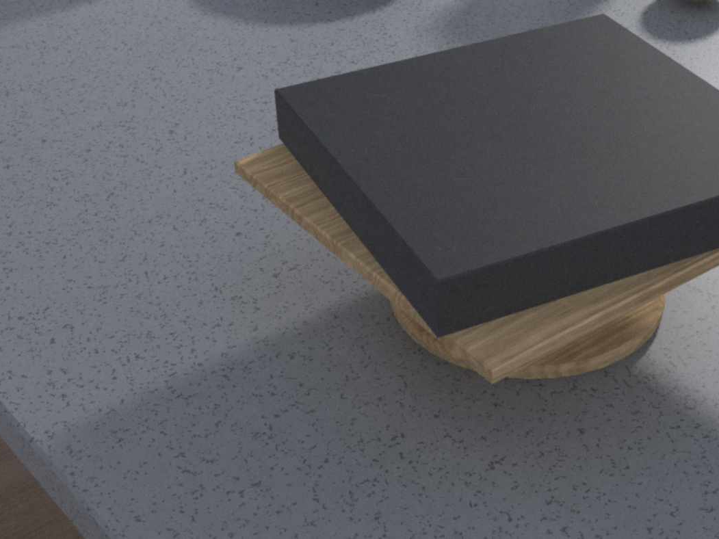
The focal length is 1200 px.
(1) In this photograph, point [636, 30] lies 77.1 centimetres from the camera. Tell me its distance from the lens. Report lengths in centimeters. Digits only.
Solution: 77.1
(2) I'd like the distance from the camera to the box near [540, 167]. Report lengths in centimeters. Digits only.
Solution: 46.8
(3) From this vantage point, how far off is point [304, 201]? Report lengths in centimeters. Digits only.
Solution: 50.3
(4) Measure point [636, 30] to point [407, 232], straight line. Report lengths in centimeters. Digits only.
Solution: 39.8
